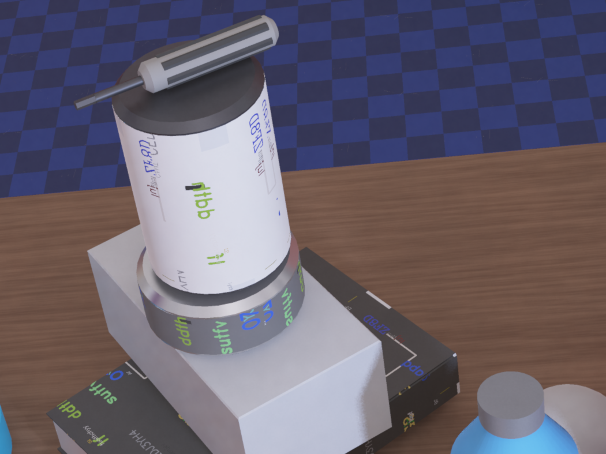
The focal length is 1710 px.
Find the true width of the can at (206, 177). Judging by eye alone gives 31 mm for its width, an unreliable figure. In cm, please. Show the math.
Depth ~ 83.4 cm
Edge pixels: (134, 200), (279, 165)
Size in the image = sqrt((279 - 134)**2 + (200 - 165)**2) = 149 px
Physical size = depth * size in the image / focal length = 83.4 * 149 / 1710 = 7.3 cm
